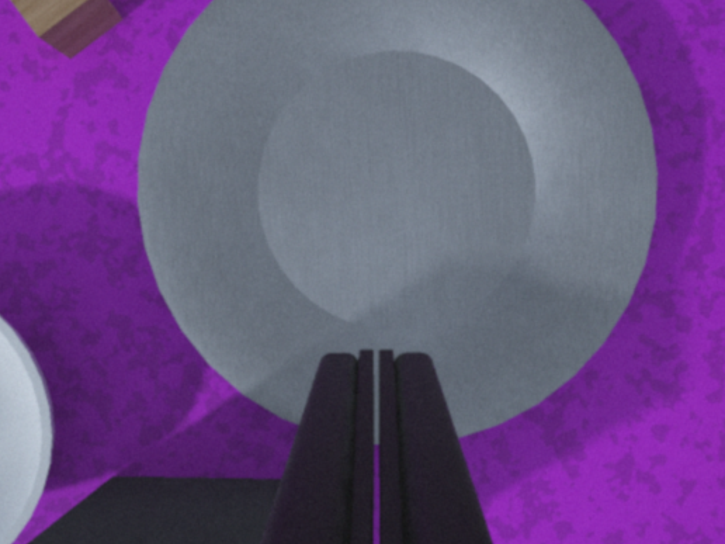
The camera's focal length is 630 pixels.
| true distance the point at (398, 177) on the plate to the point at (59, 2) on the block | 117 millimetres |
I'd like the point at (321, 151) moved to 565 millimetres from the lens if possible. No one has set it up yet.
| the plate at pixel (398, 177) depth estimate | 212 millimetres |
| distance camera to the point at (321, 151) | 213 millimetres |
